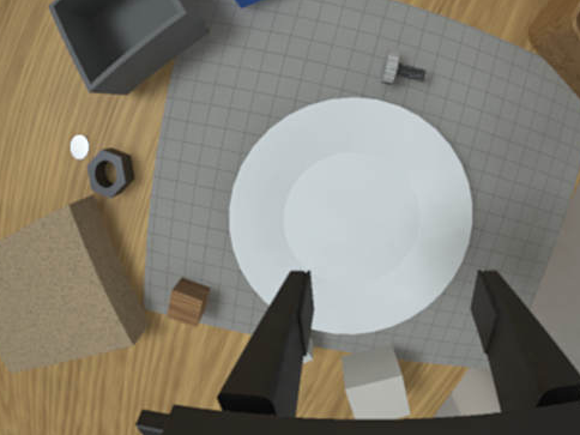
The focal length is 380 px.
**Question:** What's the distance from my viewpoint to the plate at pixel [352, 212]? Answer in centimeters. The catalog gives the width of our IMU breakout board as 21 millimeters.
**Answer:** About 33 cm.

